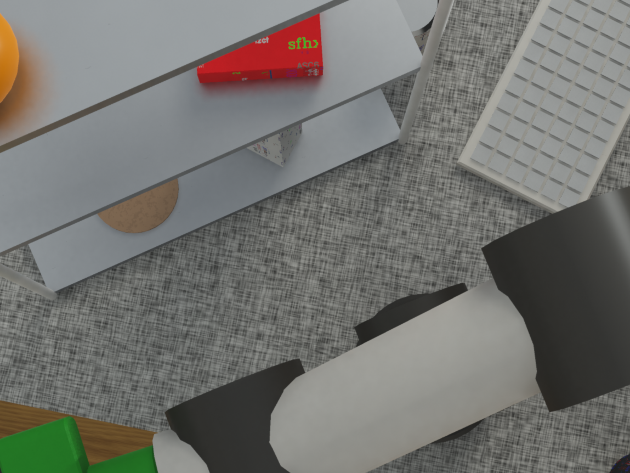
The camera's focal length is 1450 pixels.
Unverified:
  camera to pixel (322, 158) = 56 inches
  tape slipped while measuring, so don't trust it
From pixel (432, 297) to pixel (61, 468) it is 14.5 inches.
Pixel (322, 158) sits 55.4 inches from the camera.
